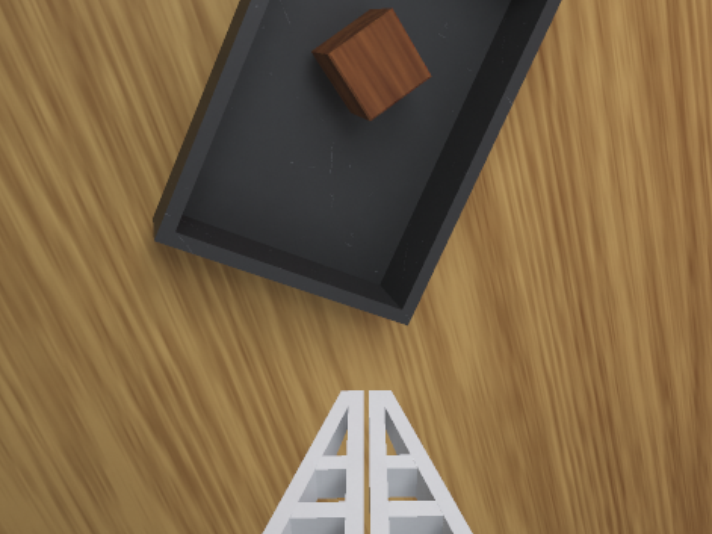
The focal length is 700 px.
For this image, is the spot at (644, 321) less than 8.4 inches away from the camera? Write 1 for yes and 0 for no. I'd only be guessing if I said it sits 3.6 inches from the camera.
0

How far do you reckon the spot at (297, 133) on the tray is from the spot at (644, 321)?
~10.6 inches.

